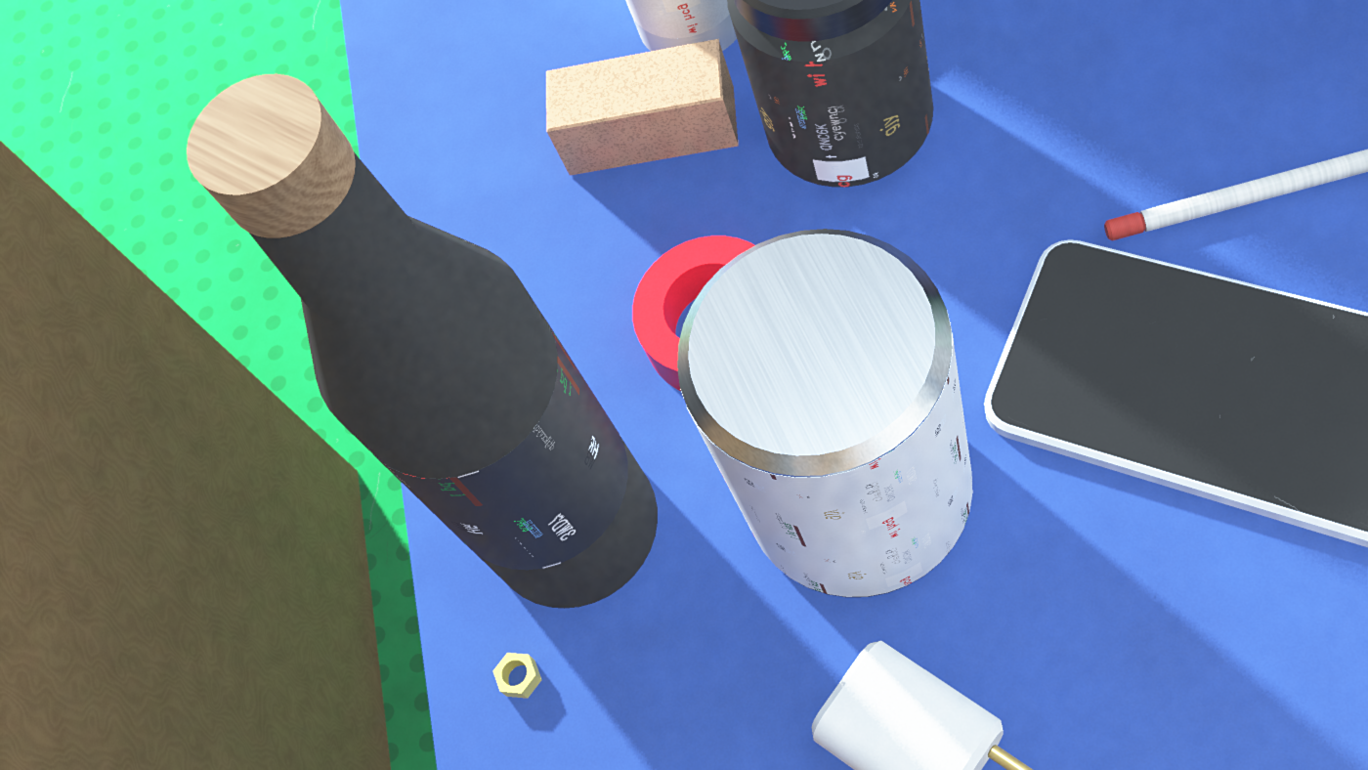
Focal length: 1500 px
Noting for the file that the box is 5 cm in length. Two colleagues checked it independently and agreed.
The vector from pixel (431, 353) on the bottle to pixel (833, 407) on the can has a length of 7 cm.
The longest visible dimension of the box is 5 cm.
